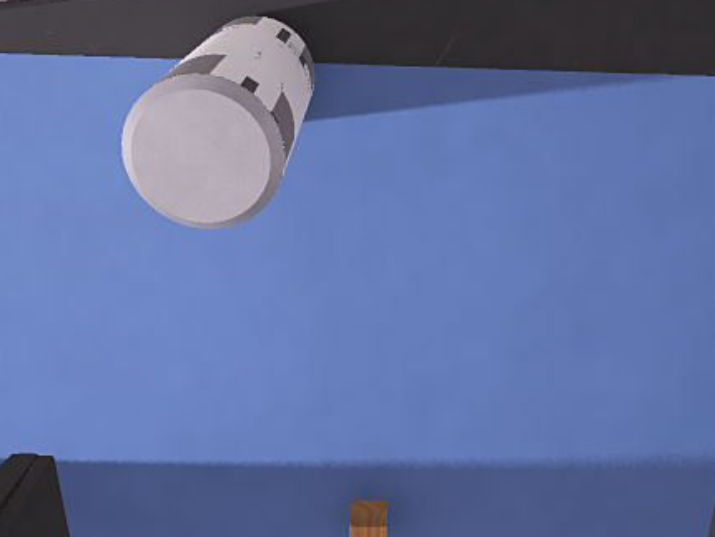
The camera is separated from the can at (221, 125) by 0.257 m.
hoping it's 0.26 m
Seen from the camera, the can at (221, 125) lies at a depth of 0.257 m.
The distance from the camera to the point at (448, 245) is 0.418 m.
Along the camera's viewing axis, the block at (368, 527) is 0.473 m out.
